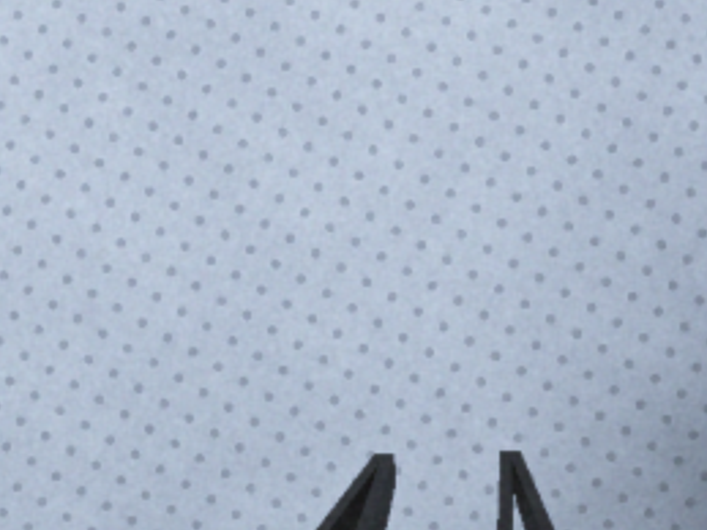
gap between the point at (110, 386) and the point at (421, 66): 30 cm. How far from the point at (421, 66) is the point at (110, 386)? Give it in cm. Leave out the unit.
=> 30
